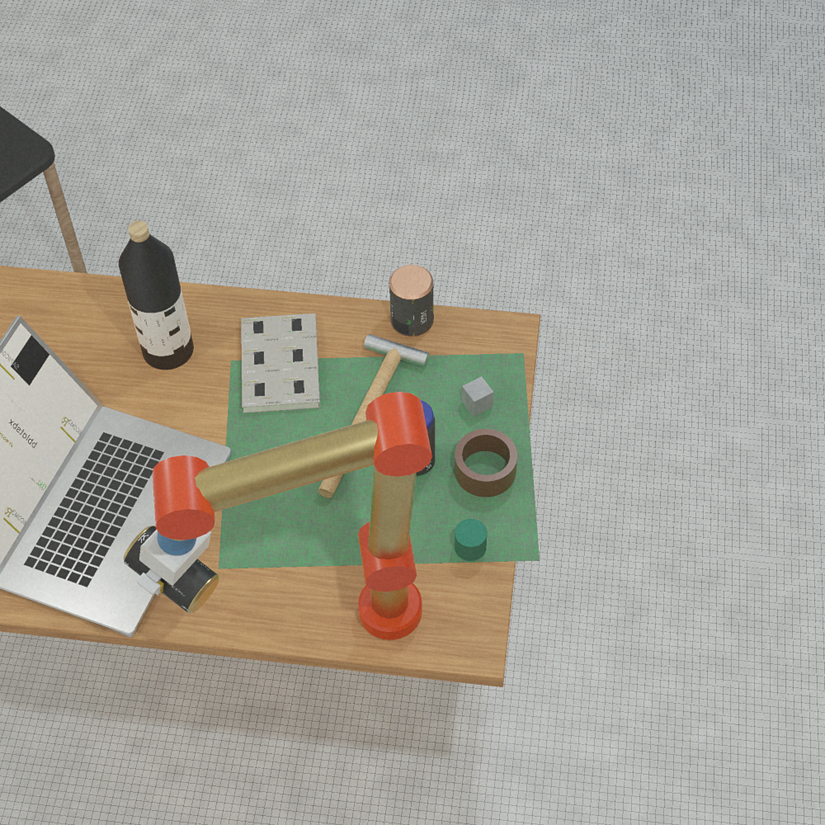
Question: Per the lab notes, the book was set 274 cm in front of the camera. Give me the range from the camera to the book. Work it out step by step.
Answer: Distance ≈ 274.0 cm, as given
Answer: 274.0 cm
